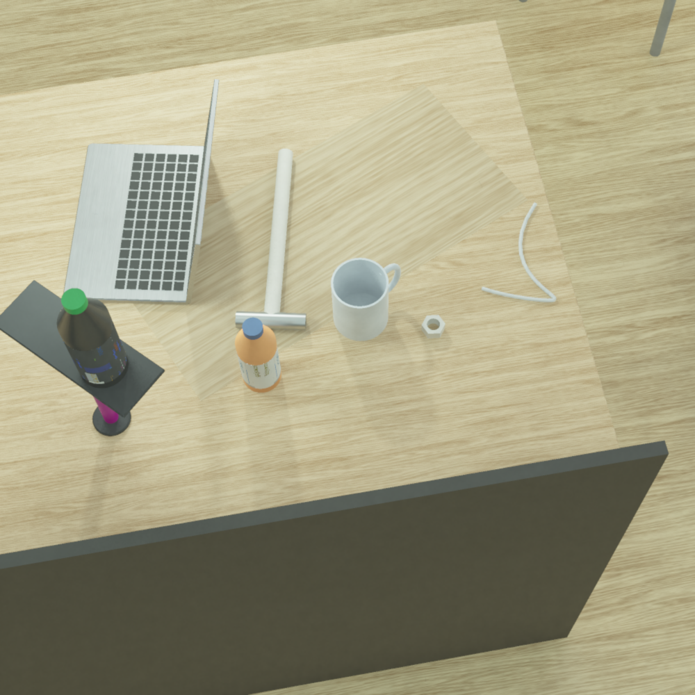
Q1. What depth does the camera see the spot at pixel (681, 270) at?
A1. 2.99 metres

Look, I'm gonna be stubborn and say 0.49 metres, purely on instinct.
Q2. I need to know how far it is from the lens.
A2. 2.99 metres

